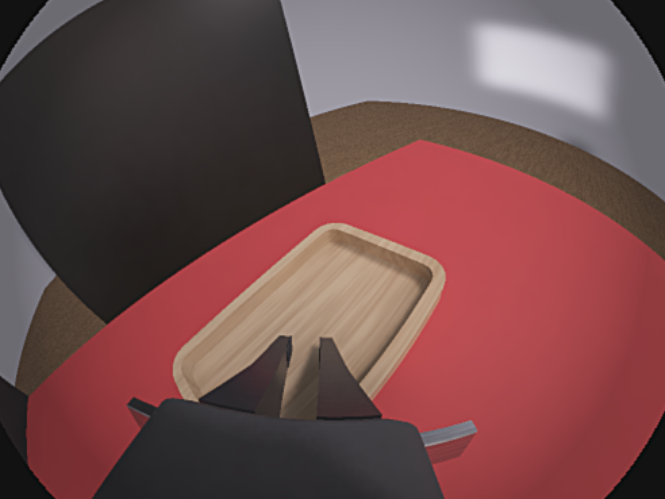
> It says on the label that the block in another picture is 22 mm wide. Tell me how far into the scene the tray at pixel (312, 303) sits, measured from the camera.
Roughly 149 mm
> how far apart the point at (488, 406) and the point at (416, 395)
Roughly 41 mm
